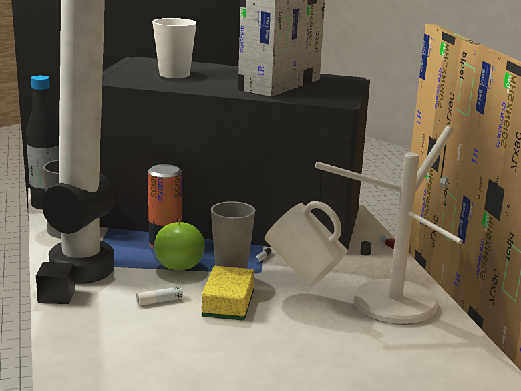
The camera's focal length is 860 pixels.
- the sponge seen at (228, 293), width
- 0.068 m
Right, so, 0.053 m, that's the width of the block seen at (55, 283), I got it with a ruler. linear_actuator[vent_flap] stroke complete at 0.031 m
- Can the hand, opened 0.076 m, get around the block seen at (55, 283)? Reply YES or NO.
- YES
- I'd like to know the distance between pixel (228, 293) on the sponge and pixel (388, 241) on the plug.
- 0.375 m
